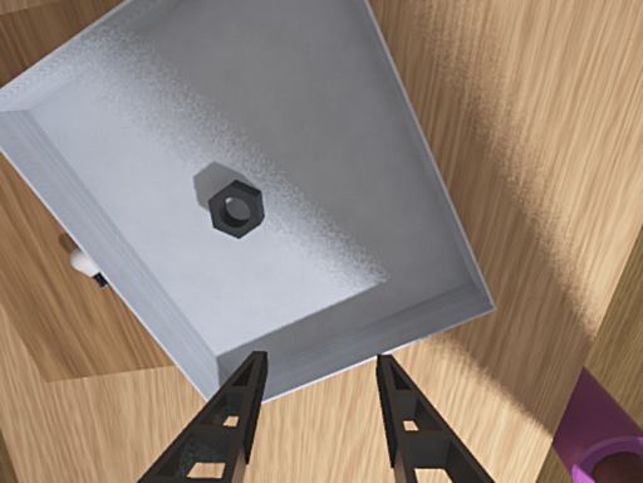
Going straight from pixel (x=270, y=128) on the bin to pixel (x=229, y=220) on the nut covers 8 cm.
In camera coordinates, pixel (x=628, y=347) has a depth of 130.3 cm.
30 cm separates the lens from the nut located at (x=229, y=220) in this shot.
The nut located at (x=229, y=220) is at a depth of 30 cm.
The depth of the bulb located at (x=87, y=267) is 31.3 cm.
